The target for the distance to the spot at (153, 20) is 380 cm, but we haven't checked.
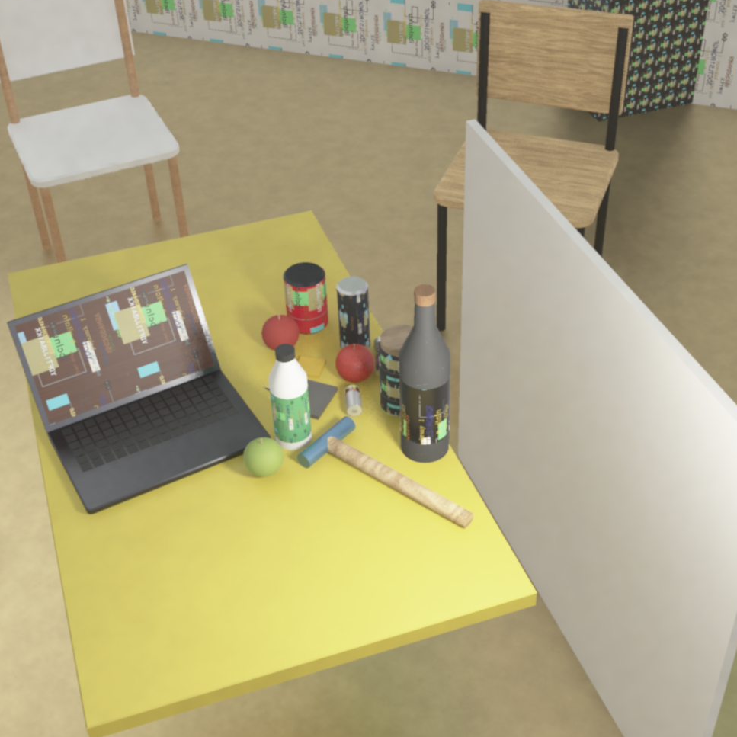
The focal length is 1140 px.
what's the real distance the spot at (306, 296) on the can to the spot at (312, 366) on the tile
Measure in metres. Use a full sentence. The direct distance between the spot at (306, 296) on the can and the spot at (312, 366) on the tile works out to 0.12 meters.
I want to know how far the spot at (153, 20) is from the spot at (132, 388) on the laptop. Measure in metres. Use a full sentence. Measured point to point, the spot at (132, 388) on the laptop and the spot at (153, 20) are 3.63 meters apart.
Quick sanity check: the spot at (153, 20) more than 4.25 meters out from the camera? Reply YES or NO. YES
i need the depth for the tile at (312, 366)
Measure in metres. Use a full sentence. The depth at the tile at (312, 366) is 1.94 meters.
